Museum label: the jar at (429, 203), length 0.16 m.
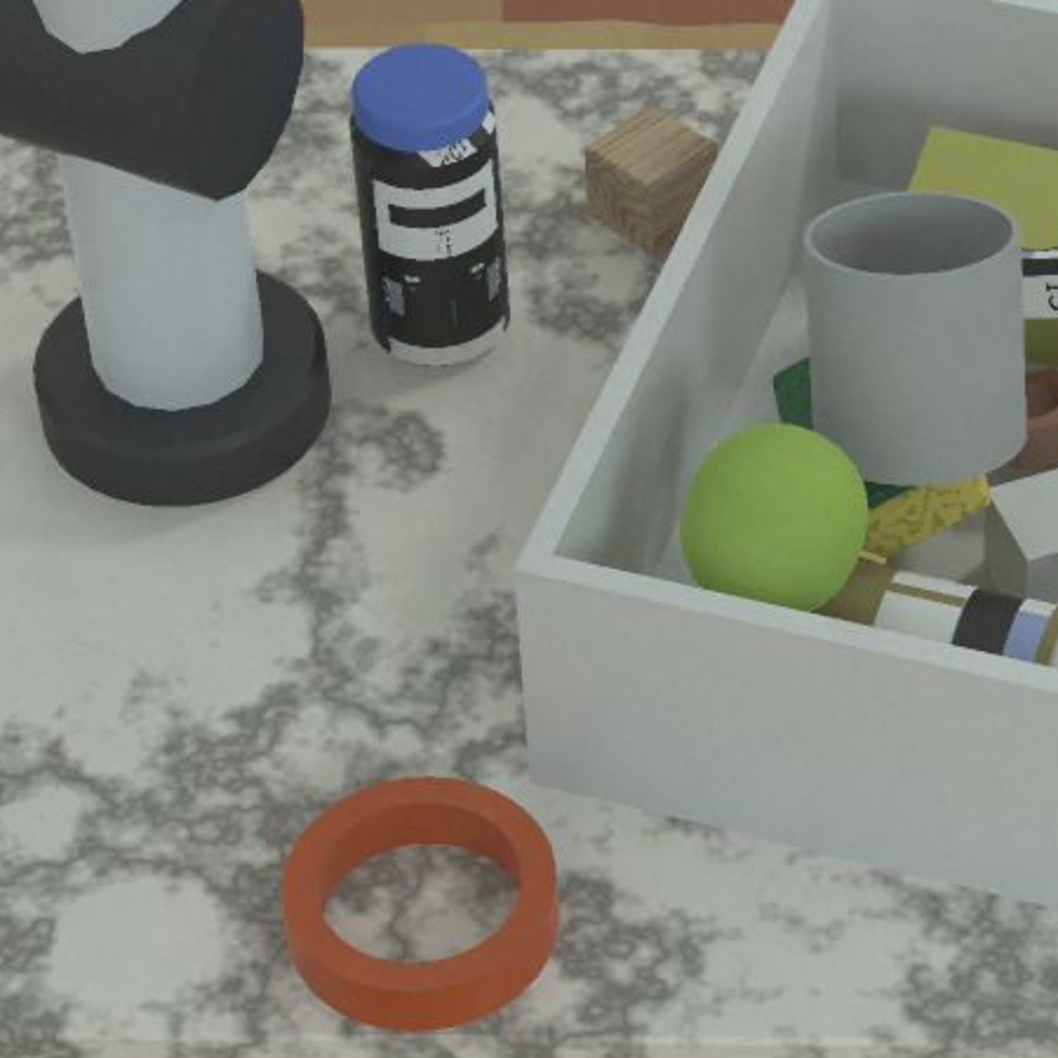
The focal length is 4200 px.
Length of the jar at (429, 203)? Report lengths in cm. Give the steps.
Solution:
Physical size ~ 16.0 cm (as stated)
So the length is 16.0 cm.
